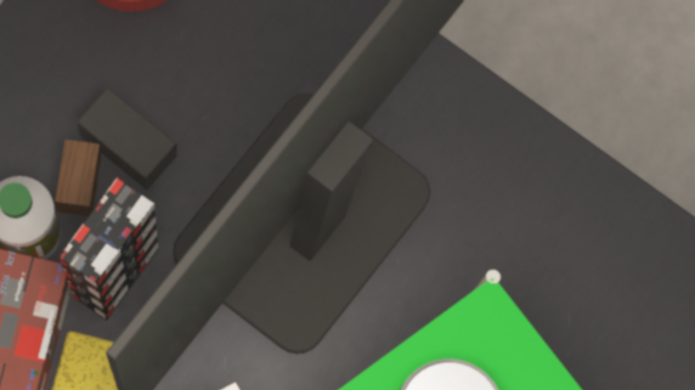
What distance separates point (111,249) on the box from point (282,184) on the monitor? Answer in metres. Approx. 0.22 meters
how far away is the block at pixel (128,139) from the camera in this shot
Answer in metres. Approx. 1.63 meters
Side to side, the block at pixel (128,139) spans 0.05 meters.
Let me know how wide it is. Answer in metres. 0.05 meters
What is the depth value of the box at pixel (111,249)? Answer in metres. Approx. 1.41 meters
